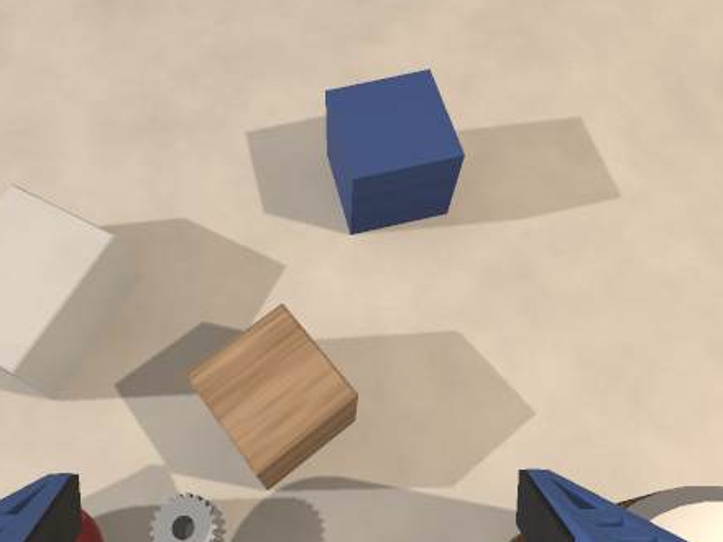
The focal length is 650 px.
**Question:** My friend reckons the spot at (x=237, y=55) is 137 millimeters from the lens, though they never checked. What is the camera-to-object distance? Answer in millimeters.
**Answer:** 352

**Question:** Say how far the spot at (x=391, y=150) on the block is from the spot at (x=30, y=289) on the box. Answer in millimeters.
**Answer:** 155

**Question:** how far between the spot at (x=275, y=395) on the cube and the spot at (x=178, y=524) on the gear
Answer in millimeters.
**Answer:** 63

